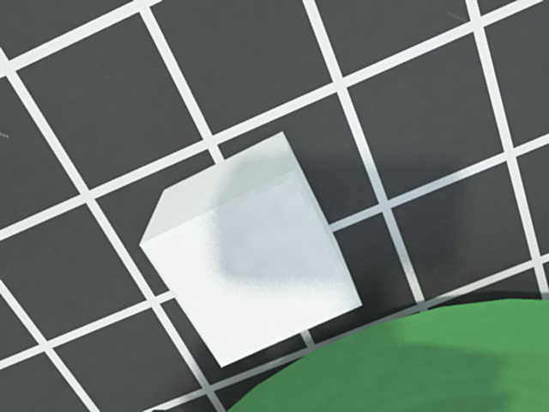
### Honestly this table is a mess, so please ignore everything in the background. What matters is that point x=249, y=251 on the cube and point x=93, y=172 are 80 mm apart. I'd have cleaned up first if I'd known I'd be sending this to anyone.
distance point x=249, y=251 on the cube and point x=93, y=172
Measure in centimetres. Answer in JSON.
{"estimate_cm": 8}

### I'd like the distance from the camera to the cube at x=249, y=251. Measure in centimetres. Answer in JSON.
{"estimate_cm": 15}

